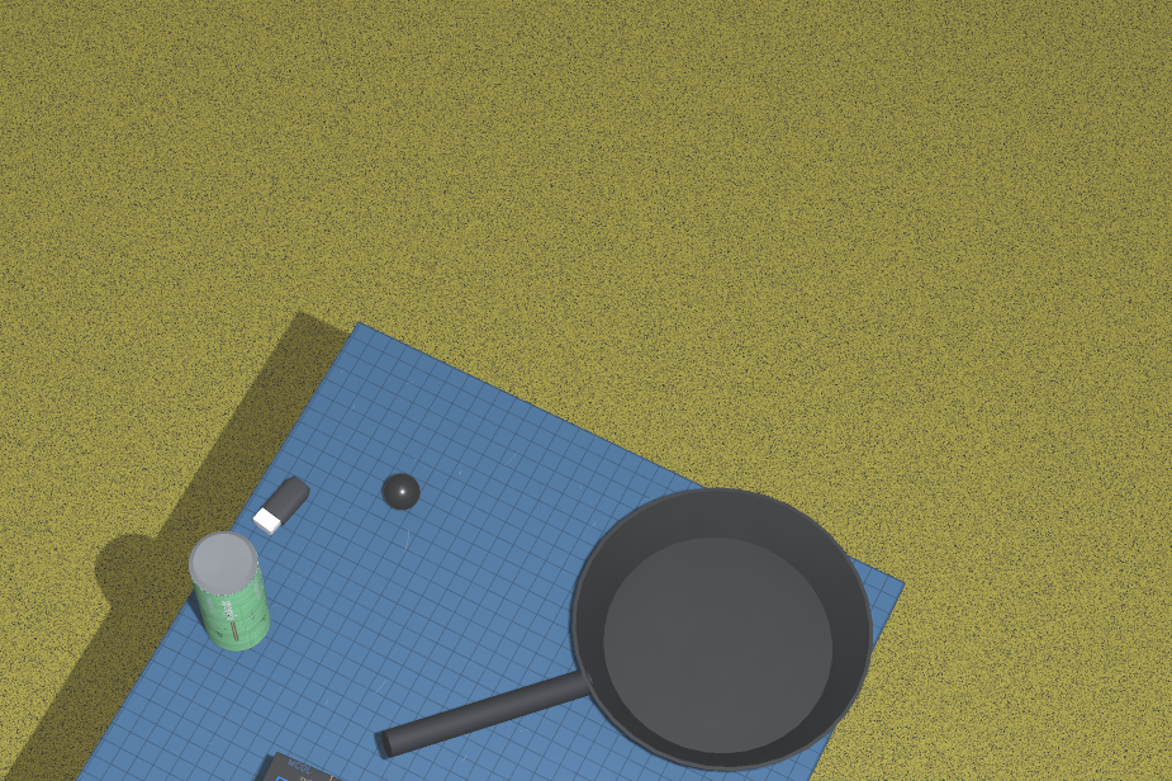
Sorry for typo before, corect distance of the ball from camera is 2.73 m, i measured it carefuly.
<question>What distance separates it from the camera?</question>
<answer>2.73 m</answer>
